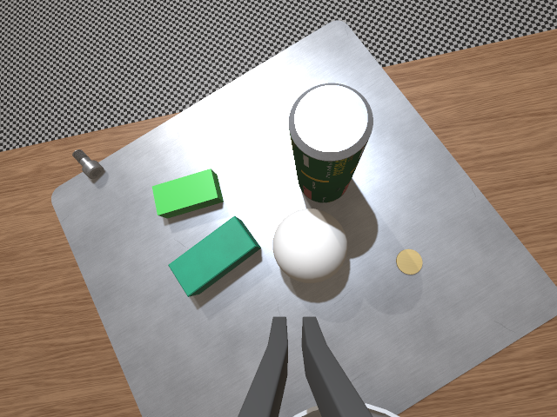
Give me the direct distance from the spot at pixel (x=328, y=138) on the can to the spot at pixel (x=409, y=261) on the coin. 0.171 m
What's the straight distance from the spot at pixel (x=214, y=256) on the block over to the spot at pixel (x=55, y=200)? 0.213 m
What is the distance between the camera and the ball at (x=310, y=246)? 0.24 m
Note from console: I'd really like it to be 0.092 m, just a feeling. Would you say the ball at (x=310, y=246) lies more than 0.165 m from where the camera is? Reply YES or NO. YES
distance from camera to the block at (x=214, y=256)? 0.283 m
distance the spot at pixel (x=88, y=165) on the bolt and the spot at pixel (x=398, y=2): 1.226 m
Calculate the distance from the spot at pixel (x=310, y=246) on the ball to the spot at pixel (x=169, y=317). 0.172 m
